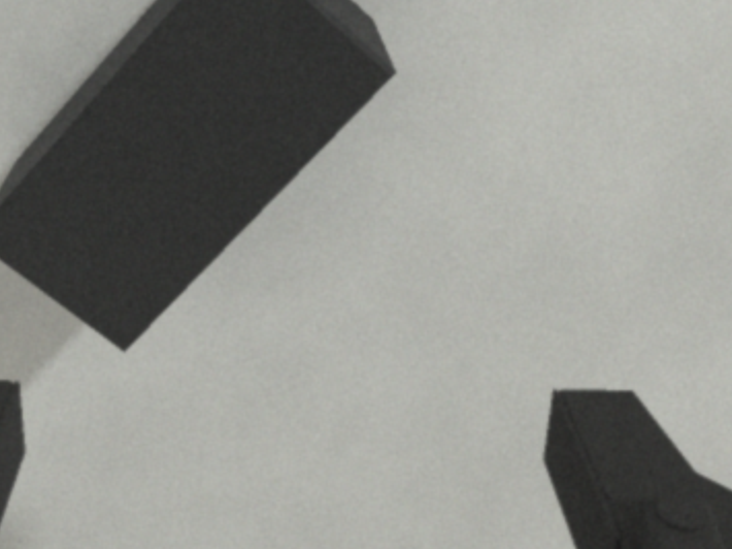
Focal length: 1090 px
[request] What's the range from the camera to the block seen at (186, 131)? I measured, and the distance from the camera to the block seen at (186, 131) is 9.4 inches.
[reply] 9.4 inches
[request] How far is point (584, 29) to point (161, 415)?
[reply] 6.6 inches
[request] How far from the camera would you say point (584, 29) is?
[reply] 11.5 inches
